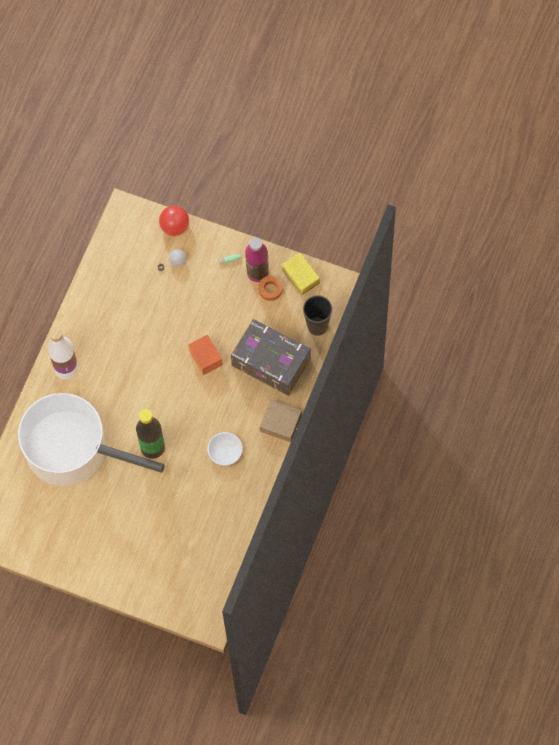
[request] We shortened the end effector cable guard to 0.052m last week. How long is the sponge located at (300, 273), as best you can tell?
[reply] 0.09m.
